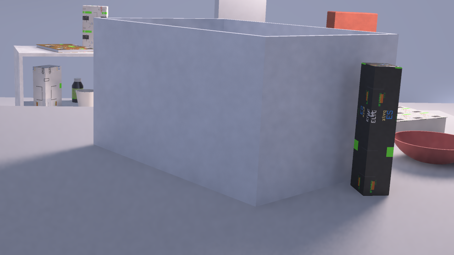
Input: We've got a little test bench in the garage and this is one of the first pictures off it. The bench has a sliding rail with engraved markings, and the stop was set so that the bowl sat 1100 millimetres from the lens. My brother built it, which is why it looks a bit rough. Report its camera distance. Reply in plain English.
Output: The range from the camera to the bowl is 1100 millimetres.
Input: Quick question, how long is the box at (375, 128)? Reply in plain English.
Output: Along its longest axis, the box at (375, 128) measures 178 millimetres.
